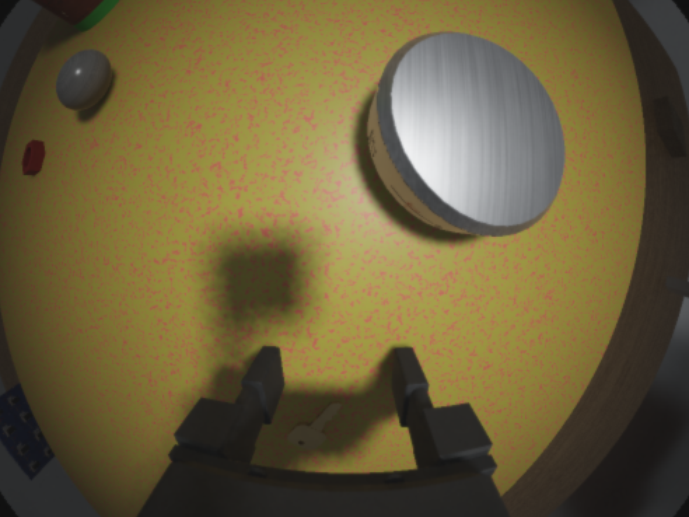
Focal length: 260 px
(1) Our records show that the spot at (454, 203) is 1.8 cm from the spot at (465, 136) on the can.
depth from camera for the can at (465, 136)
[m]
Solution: 0.055
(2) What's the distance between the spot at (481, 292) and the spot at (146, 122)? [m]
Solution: 0.152
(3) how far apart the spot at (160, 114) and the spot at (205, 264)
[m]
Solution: 0.066
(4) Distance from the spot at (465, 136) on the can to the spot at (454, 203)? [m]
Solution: 0.018
